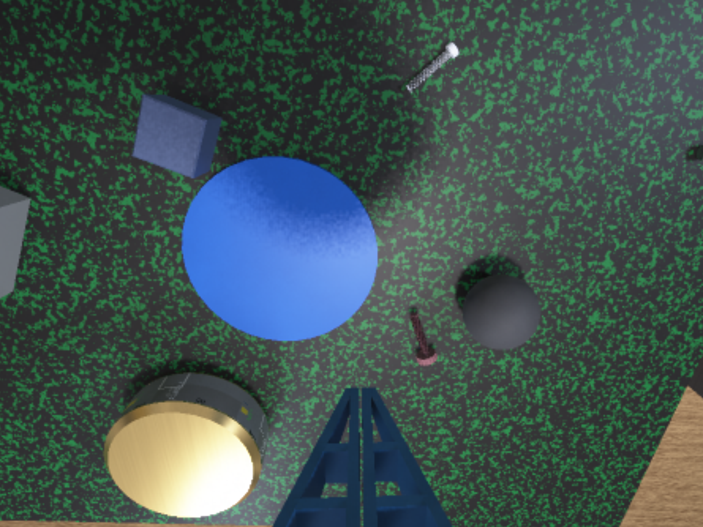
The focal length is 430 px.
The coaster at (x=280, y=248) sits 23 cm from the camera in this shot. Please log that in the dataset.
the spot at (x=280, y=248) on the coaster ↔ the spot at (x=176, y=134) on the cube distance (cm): 7
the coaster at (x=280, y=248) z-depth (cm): 23
